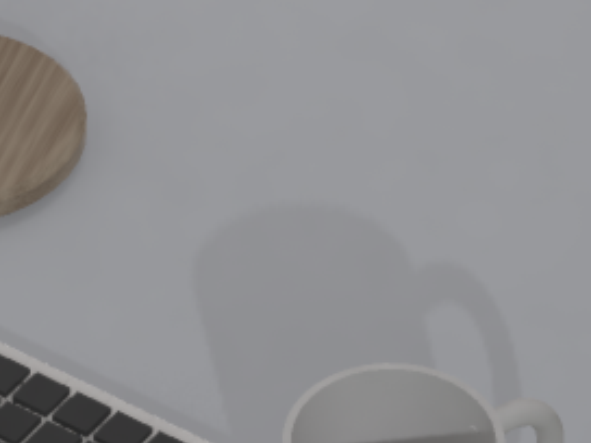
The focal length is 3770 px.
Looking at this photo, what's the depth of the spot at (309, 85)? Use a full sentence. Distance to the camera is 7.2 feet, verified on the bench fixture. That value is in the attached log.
The distance from the camera to the spot at (309, 85) is 7.2 feet.
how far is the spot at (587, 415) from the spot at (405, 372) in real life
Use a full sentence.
In the real scene, the spot at (405, 372) and the spot at (587, 415) are separated by 0.6 feet, point to point.
